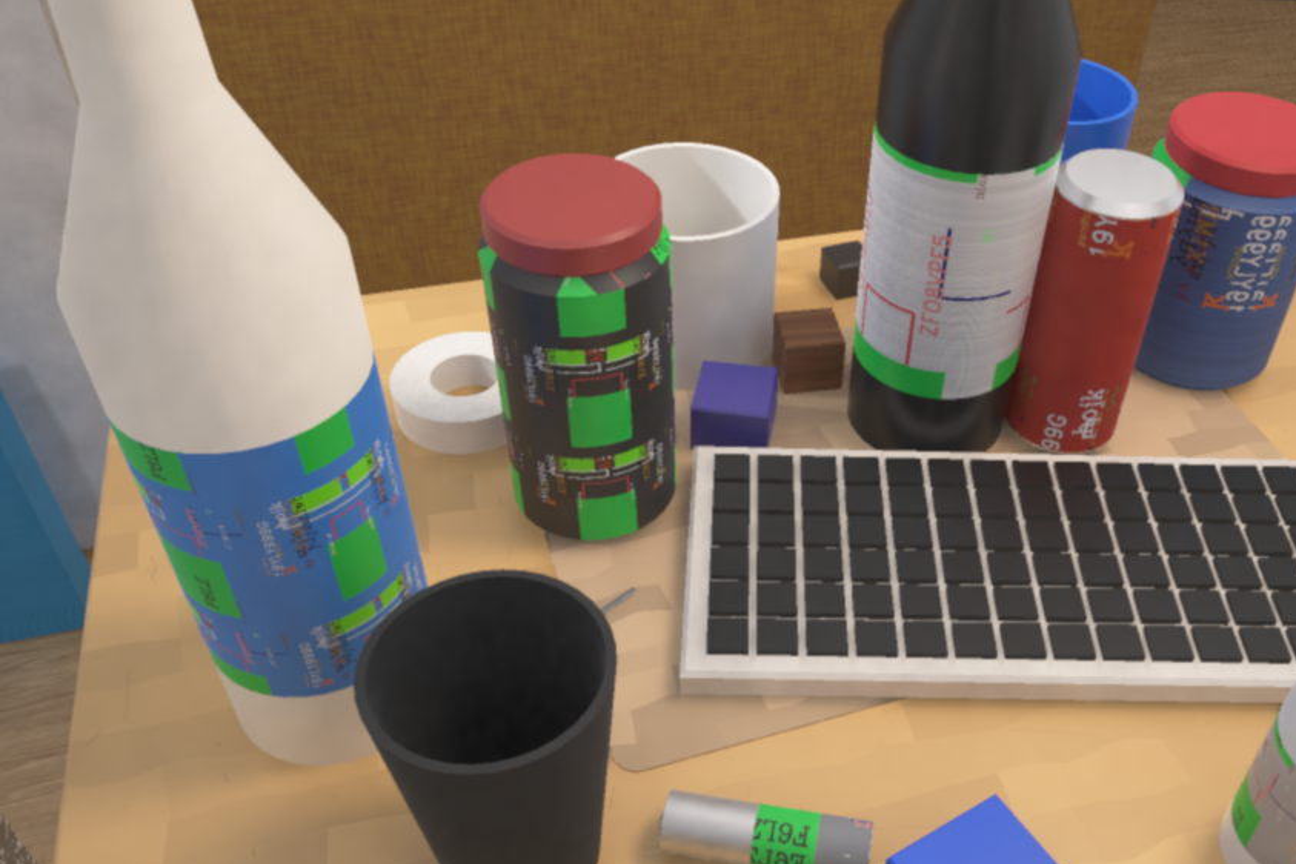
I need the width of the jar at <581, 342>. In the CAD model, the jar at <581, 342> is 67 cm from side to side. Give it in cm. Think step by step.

67 cm can't be right, so I'll go by the picture.
Depth ≈ 47.1 cm
Endpoints: (495, 348), (673, 344)
Span in pixels = √((673 − 495)² + (348 − 344)²) = 178 px
Focal length ≈ 1230 px
Physical span = depth × span in pixels / focal length = 47.1 × 178 / 1230 = 6.8 cm
